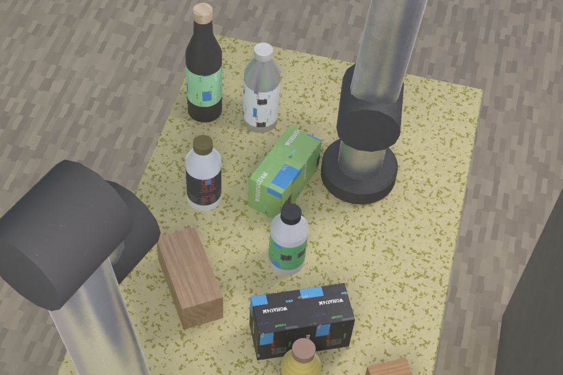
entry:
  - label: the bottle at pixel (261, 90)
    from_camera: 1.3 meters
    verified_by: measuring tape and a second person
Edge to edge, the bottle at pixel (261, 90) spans 0.05 meters.
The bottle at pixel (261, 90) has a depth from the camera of 1.3 meters.
